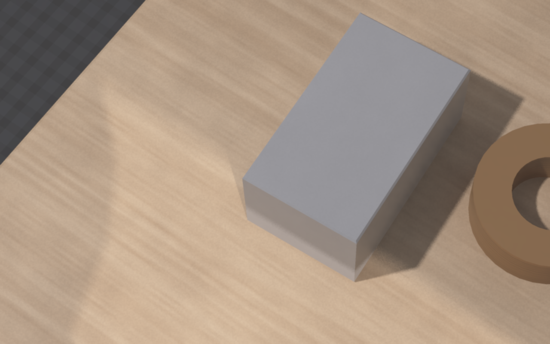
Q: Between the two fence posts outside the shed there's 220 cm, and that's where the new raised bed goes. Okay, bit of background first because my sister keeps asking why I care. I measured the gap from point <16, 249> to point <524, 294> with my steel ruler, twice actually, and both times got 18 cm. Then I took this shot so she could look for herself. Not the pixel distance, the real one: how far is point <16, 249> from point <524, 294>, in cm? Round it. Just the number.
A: 18
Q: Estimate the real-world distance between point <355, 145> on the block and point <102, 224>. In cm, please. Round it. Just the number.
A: 10
